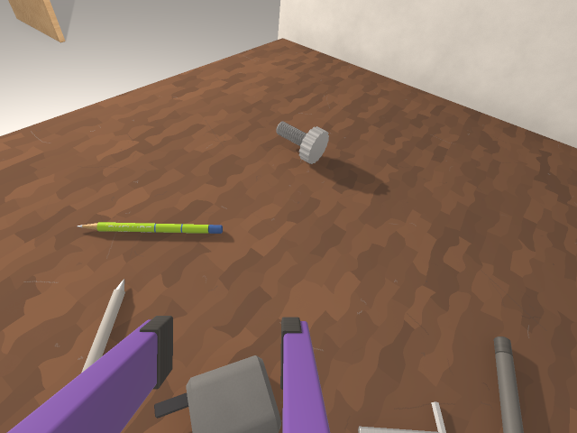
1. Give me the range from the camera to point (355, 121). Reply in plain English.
Point (355, 121) has a depth from the camera of 419 millimetres.
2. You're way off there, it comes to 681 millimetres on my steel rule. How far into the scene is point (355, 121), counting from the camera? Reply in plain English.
Point (355, 121) has a depth from the camera of 681 millimetres.
